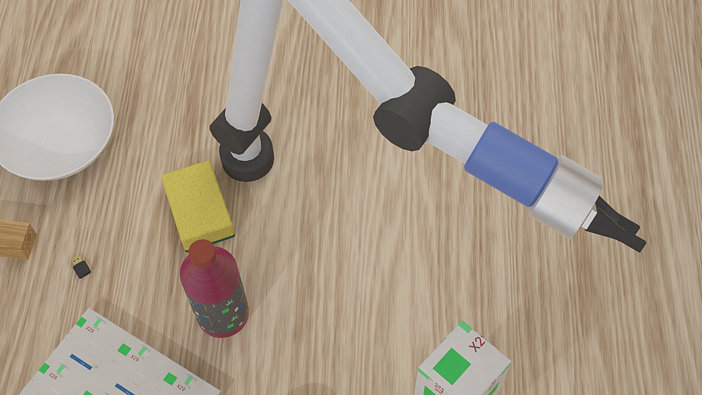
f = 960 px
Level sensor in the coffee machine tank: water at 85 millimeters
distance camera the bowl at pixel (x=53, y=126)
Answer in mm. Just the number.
1383
